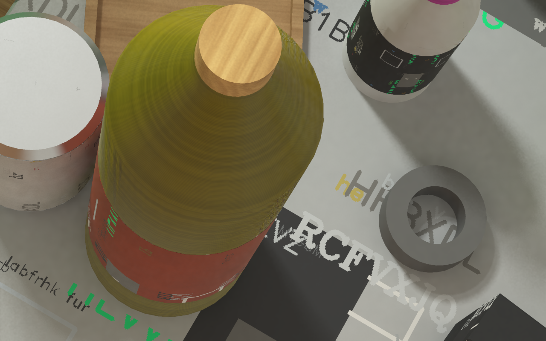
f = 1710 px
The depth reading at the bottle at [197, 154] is 65.1cm.
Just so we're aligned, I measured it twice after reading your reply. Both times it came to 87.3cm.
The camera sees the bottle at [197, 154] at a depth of 87.3cm.
